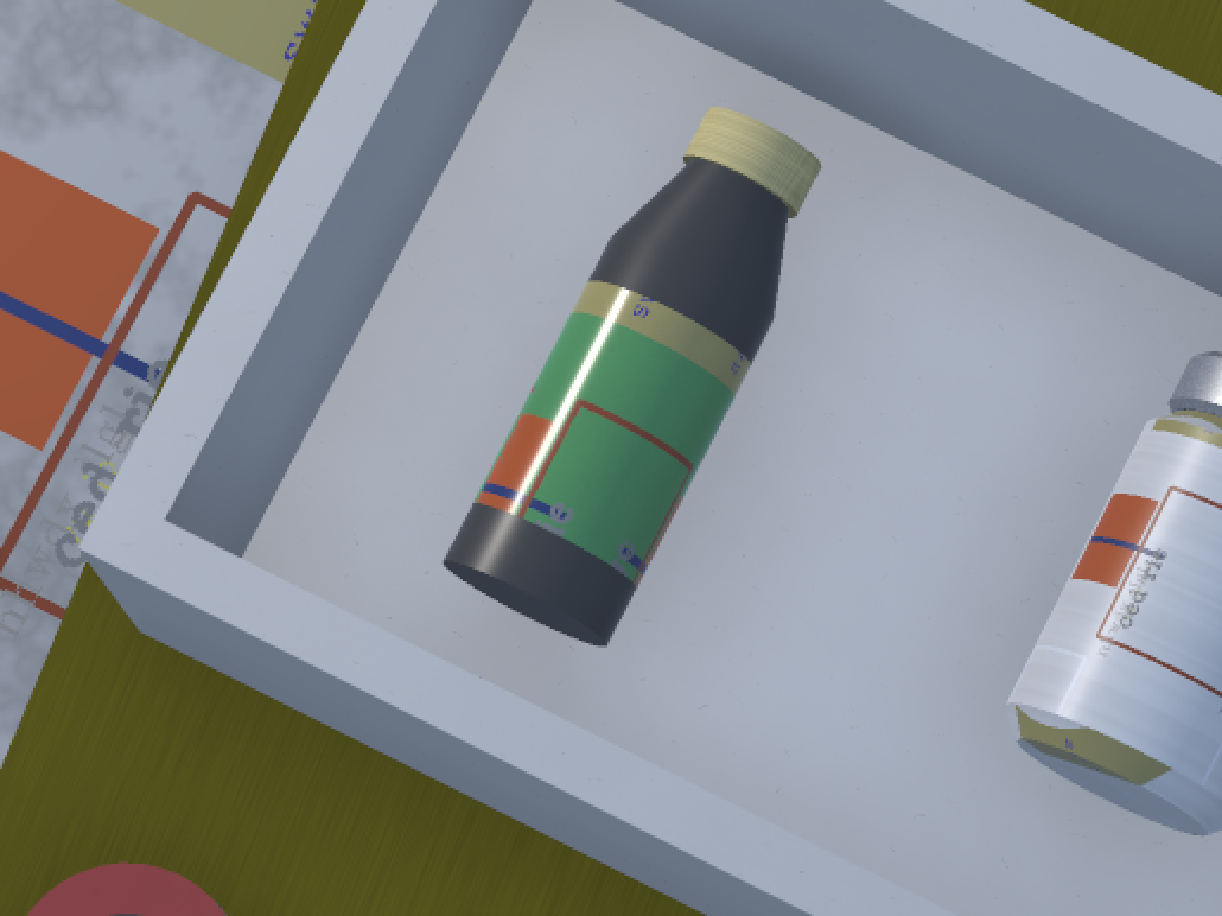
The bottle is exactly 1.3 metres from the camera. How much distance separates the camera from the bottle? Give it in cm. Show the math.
Distance ≈ 130.0 cm (as stated)
Answer: 130.0 cm
